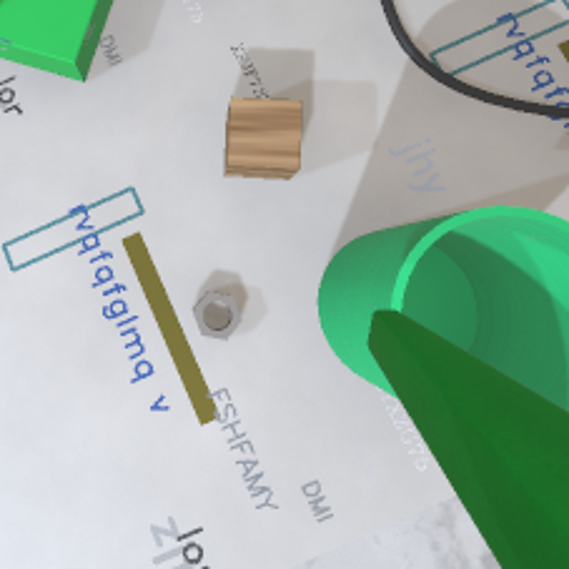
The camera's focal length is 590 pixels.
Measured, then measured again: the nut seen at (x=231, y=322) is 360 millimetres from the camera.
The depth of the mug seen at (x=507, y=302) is 357 millimetres.
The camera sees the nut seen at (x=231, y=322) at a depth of 360 millimetres.
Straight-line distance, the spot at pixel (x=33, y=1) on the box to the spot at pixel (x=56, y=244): 155 millimetres.
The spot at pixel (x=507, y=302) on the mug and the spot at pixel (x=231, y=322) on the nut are 144 millimetres apart.
